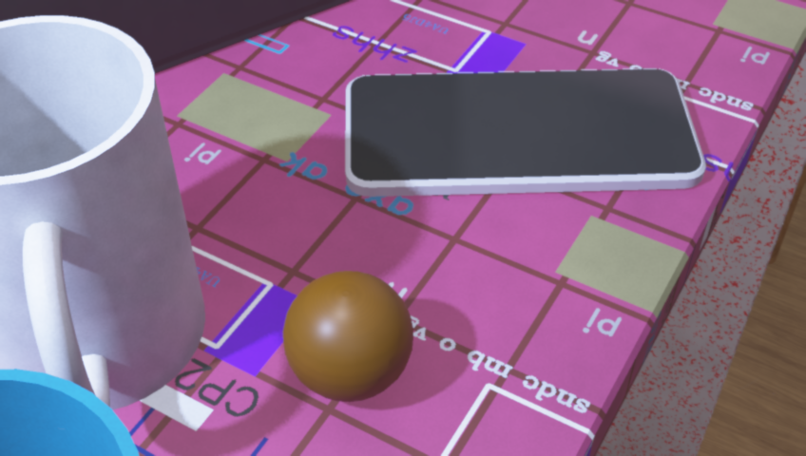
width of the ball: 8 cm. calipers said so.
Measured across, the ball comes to 8 cm.
